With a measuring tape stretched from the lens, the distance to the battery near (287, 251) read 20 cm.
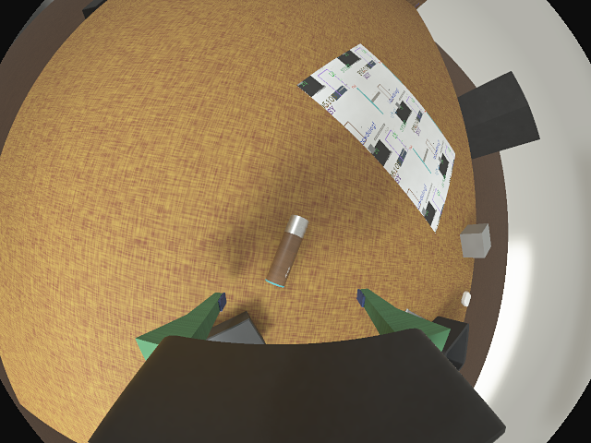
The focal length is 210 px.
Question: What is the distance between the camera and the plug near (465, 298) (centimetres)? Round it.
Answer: 34 cm

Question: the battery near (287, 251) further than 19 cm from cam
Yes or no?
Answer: yes

